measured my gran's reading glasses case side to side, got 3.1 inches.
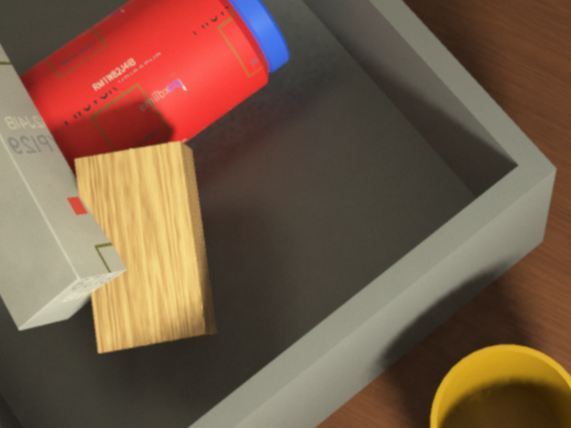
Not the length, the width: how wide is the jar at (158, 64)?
Around 3.2 inches.
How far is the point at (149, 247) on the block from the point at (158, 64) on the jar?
Around 4.2 inches.
